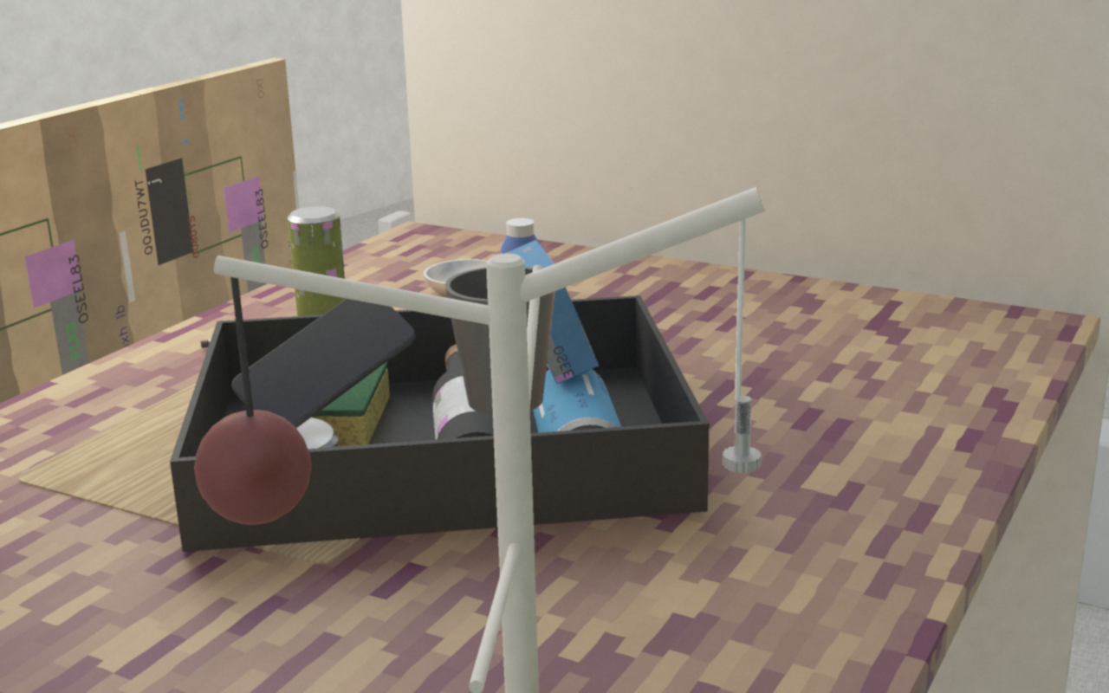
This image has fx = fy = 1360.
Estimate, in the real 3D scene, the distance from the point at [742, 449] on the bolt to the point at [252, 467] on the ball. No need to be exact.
approximately 0.24 metres
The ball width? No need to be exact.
approximately 0.06 metres
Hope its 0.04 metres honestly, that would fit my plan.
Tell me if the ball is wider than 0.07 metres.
nope
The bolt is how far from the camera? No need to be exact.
approximately 0.67 metres
